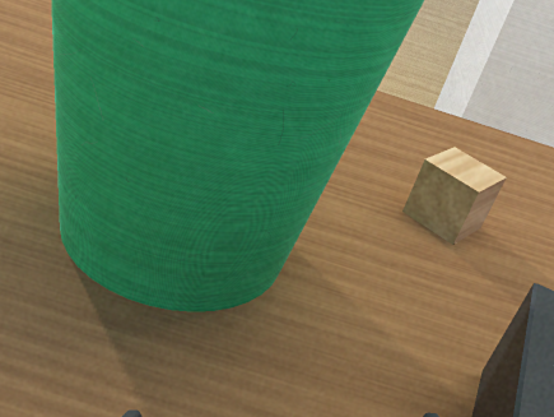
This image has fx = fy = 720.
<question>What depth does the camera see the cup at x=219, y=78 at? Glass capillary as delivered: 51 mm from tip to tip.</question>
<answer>Approx. 135 mm</answer>
